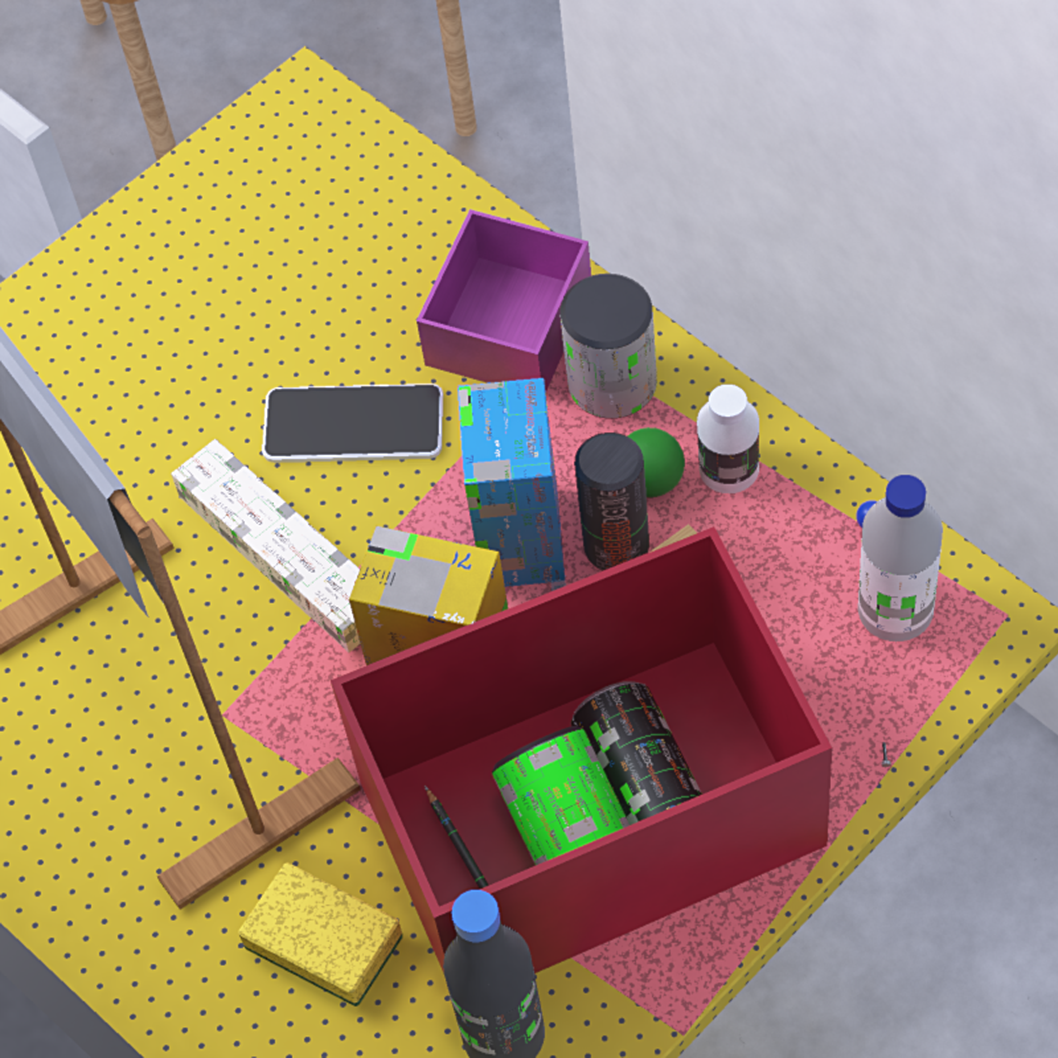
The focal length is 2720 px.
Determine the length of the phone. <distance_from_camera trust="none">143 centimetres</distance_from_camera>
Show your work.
Depth ≈ 223.4 cm
Endpoints: (264, 425), (441, 420)
Size in pixels = √((441 - 264)² + (425 - 420)²) = 177 px
Physical size = depth × size in pixels / focal length = 223.4 × 177 / 2720 = 14.5 cm
